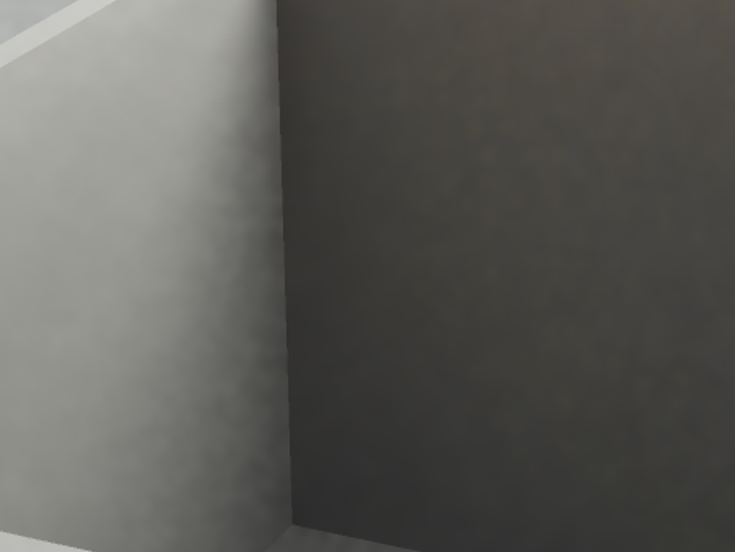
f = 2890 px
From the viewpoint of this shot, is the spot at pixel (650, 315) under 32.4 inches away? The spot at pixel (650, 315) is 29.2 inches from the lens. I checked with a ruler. Yes
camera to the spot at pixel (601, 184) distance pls Depth: 28.9 inches.
